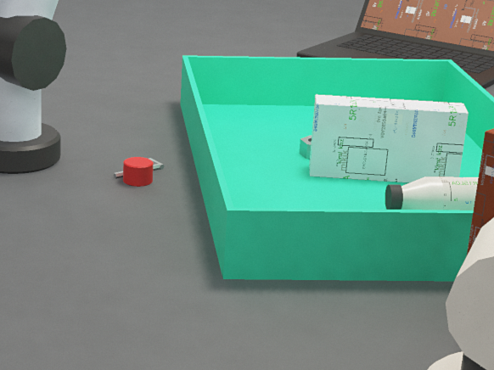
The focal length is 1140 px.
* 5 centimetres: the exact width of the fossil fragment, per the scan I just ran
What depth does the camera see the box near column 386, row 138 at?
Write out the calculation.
Real span: about 10.1 cm
Endpoints: (386, 180), (391, 99)
Apparent span = sqrt((391 - 386)^2 + (180 - 99)^2) = 81 px
Distance = focal length * real span / apparent span = 1140 * 10.1 / 81 = 142.1 cm
